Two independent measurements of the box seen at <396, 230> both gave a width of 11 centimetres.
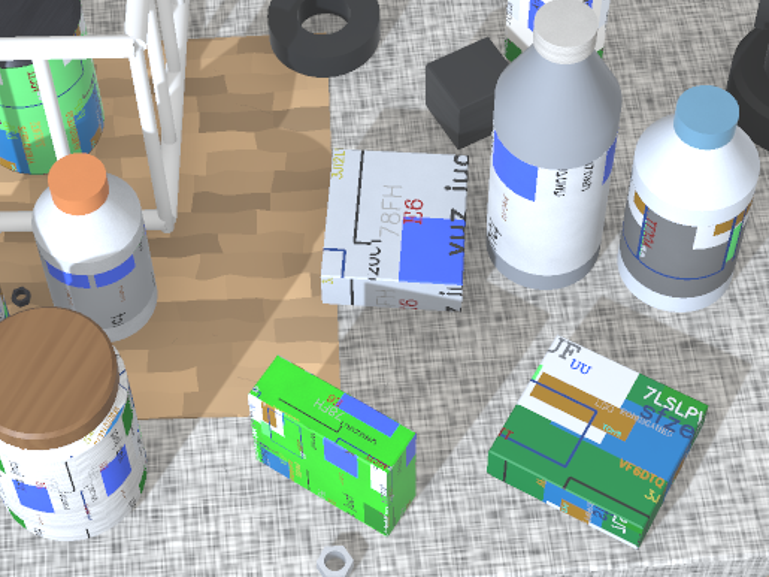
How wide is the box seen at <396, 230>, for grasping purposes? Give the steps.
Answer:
Actual size = 11.0 cm (given)
Answer: 11.0 cm
